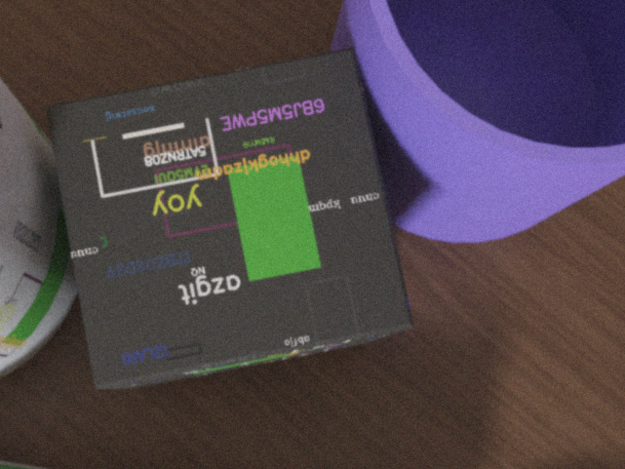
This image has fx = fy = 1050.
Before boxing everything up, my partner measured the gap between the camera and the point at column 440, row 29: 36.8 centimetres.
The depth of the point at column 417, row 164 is 28.3 centimetres.
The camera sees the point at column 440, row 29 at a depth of 36.8 centimetres.
